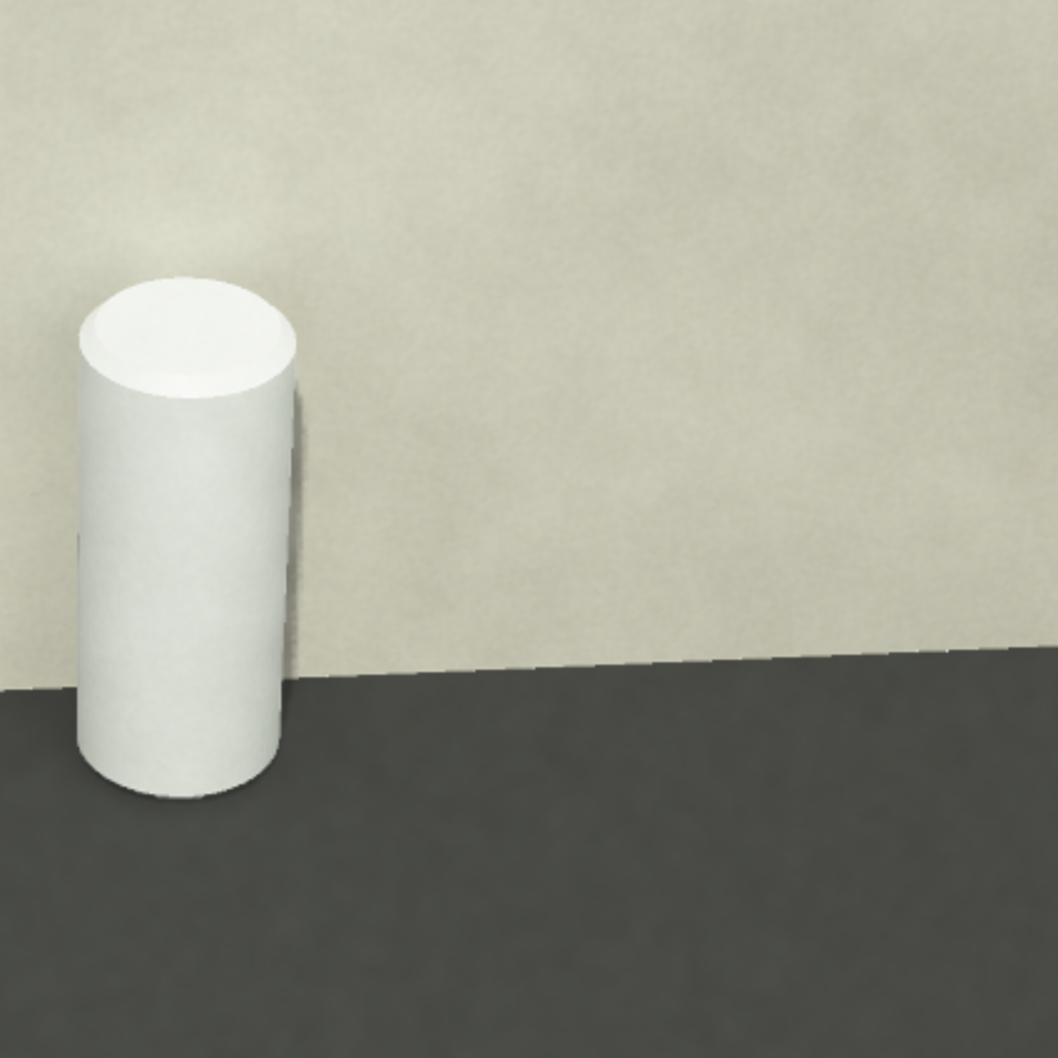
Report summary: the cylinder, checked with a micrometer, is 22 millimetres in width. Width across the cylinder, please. 22 millimetres
